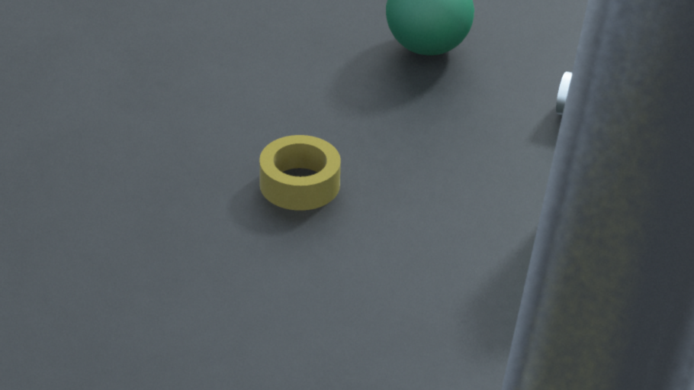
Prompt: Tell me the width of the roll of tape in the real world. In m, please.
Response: 0.05 m

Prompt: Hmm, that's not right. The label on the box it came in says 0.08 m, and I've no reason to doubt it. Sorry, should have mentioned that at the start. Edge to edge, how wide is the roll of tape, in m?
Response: 0.08 m

